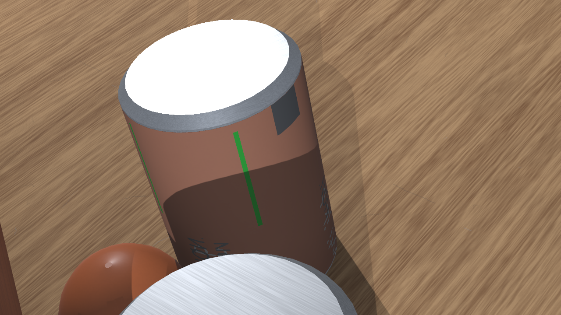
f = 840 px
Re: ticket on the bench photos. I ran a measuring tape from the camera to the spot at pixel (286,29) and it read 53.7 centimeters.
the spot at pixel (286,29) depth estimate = 53.7 centimeters
